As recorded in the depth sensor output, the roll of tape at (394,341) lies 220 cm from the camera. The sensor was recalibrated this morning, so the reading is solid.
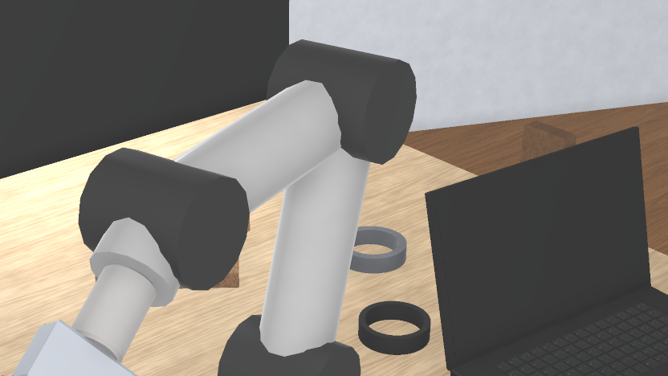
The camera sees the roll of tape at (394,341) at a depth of 220 cm.
